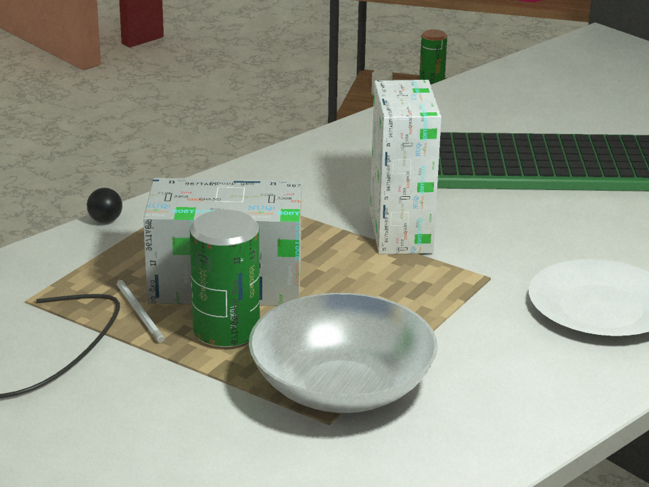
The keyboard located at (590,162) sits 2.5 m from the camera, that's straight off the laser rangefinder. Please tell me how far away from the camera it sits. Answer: 2.5 m
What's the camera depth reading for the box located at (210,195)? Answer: approx. 2.12 m
